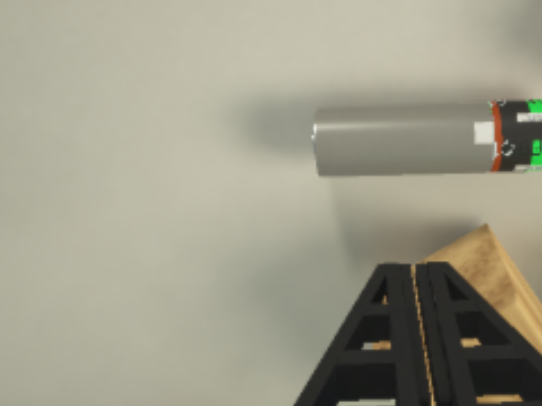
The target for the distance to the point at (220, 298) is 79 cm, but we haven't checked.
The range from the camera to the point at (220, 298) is 21 cm.
